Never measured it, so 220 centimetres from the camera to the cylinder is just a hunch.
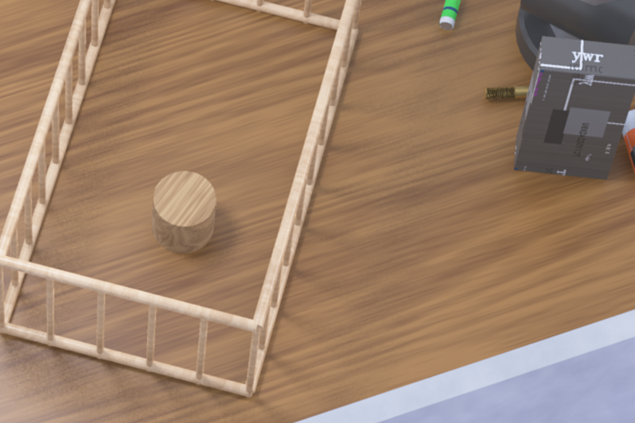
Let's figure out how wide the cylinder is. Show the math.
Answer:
Distance from the camera ≈ 294.5 cm
Edges: (153, 210), (214, 213)
Span in the image = √((214 - 153)² + (213 - 210)²) = 61 px
Focal length ≈ 3140 px
Physical span = distance from the camera × span in the image / focal length = 294.5 × 61 / 3140 = 5.7 cm
